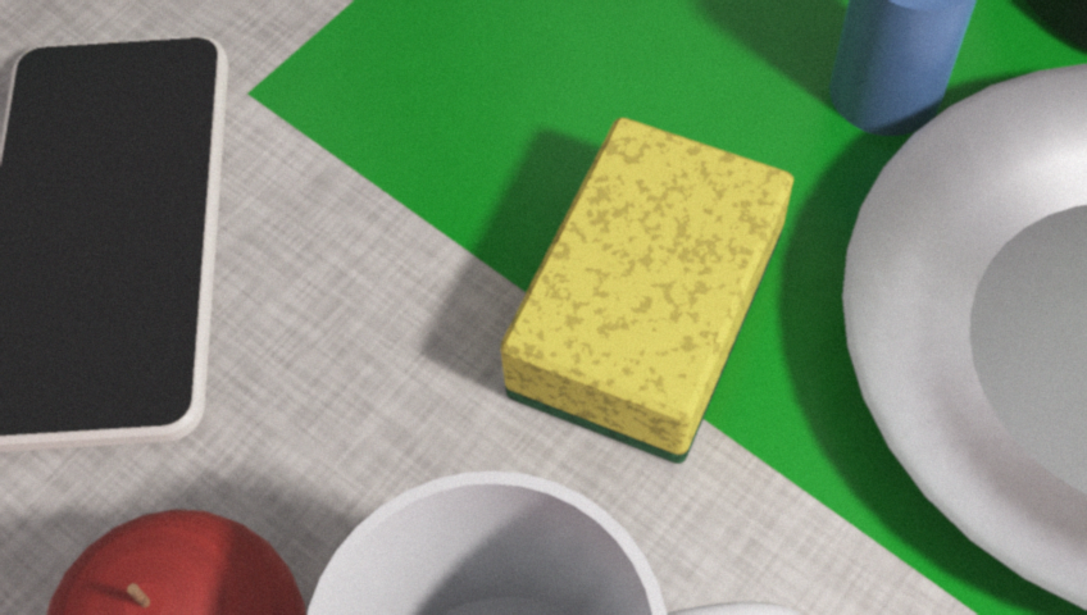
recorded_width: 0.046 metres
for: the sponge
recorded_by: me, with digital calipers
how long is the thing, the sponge around 0.072 metres
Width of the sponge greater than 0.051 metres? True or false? false
